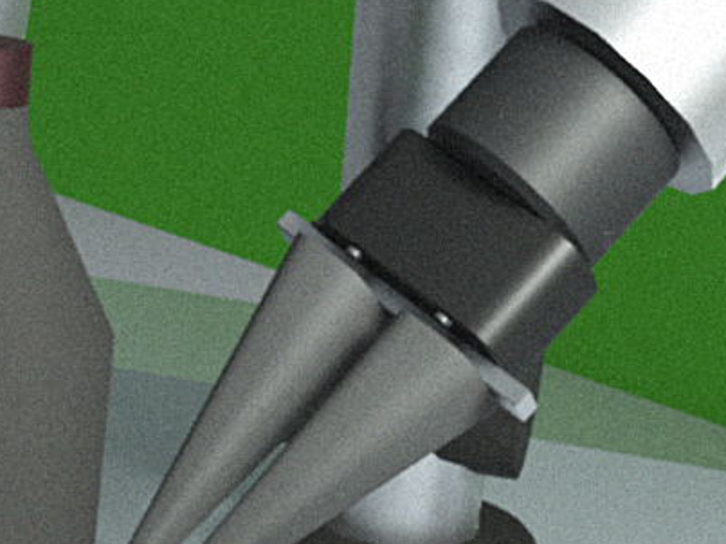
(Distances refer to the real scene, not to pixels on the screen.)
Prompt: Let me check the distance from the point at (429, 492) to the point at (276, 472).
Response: Approx. 49.9 cm.

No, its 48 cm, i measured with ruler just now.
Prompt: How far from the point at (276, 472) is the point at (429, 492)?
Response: 48 cm.

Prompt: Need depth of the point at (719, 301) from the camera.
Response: Approx. 478.2 cm.

